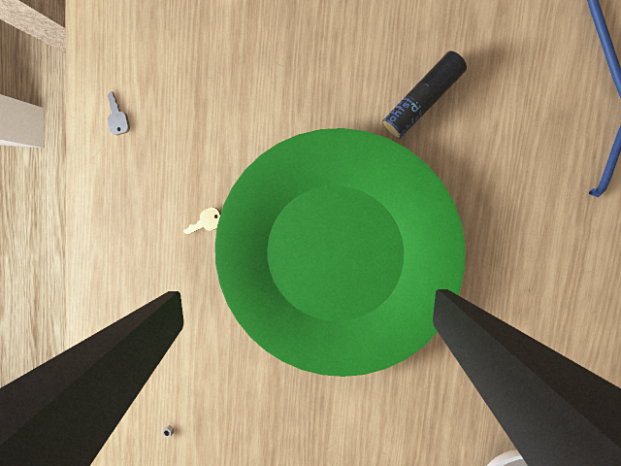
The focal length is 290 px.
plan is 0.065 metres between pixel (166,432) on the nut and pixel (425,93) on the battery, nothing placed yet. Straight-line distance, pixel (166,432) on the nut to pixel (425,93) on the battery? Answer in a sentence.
The Euclidean distance from pixel (166,432) on the nut to pixel (425,93) on the battery measures 0.413 metres.

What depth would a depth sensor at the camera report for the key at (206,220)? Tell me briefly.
The depth at the key at (206,220) is 0.284 metres.

